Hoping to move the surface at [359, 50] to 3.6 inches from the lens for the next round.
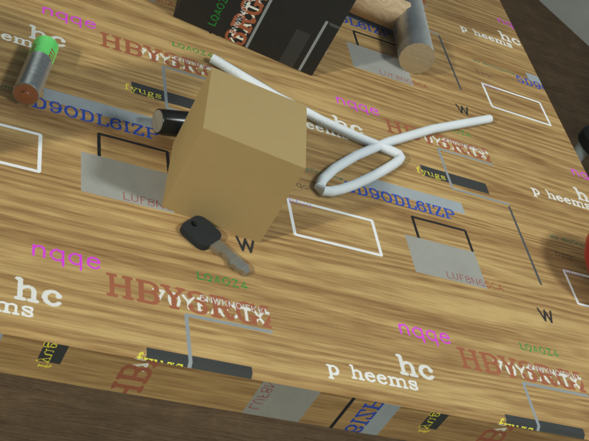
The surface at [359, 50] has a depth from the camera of 31.1 inches.
